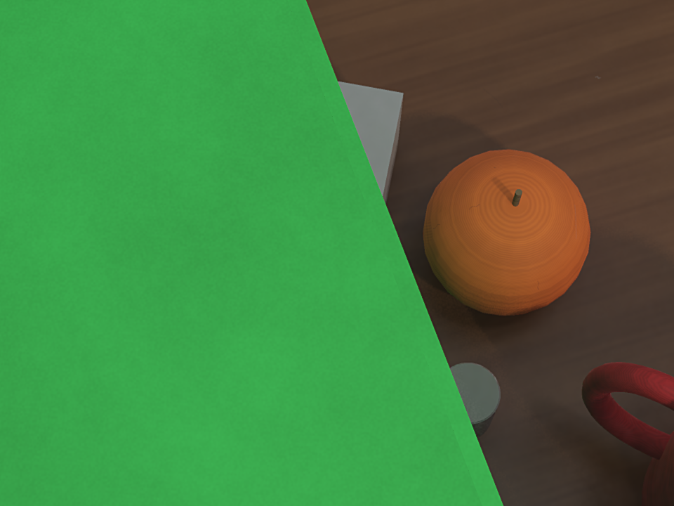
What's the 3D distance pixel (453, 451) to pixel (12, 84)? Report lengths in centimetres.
about 12.7 cm
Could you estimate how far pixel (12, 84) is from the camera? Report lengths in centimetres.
about 32.8 cm
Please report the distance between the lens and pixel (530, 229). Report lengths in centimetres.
about 52.3 cm
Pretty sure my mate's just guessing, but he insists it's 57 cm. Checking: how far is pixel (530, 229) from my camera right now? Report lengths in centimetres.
about 52.3 cm
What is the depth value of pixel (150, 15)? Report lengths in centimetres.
about 33.5 cm
